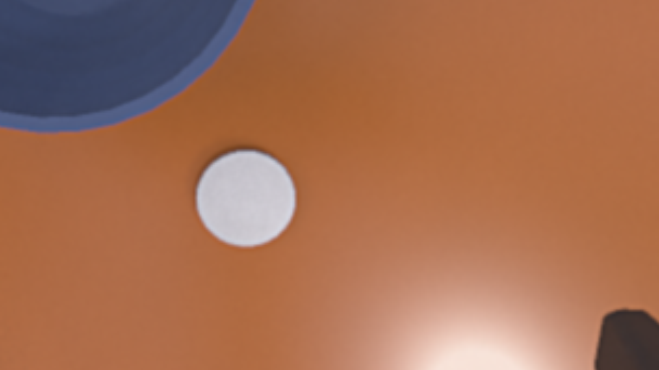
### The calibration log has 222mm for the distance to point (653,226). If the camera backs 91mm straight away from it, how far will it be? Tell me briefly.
It works out to 313mm.

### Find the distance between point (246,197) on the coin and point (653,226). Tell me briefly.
Straight line: 96mm.

